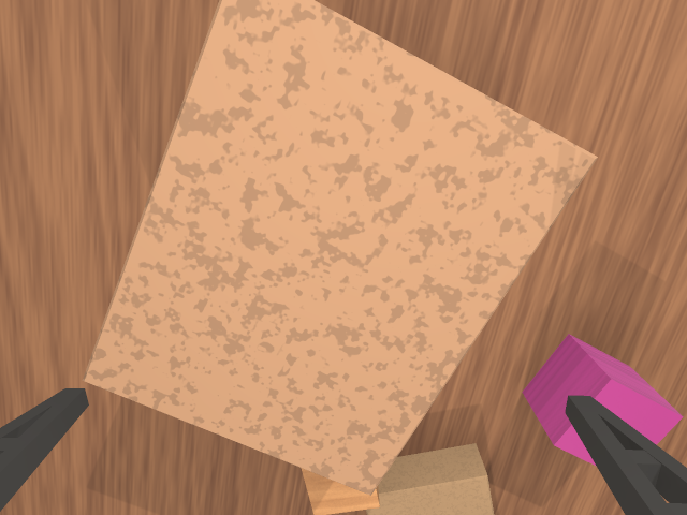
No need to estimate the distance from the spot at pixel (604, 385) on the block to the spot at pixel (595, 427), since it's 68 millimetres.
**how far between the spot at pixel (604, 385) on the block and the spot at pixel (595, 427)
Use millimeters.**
68 mm

